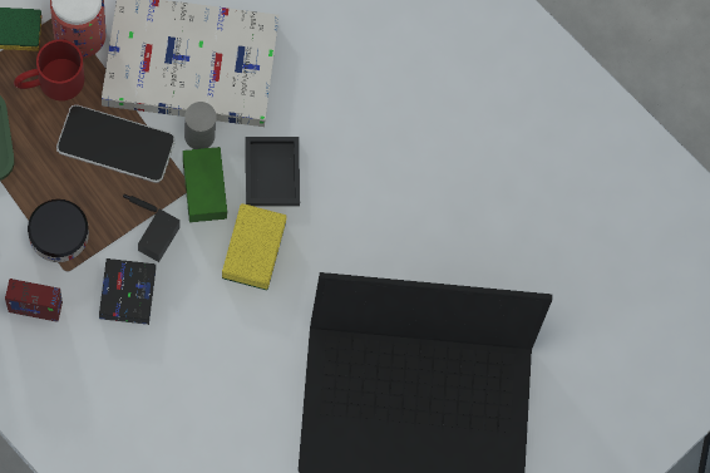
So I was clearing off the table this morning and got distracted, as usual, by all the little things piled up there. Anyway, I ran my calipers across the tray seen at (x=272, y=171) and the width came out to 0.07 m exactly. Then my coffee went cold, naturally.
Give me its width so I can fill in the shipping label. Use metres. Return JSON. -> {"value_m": 0.07}
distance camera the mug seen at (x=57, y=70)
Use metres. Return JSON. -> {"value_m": 3.36}
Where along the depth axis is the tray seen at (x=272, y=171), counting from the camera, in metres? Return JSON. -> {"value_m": 3.33}
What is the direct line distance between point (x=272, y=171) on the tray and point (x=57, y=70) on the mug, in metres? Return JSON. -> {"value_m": 0.32}
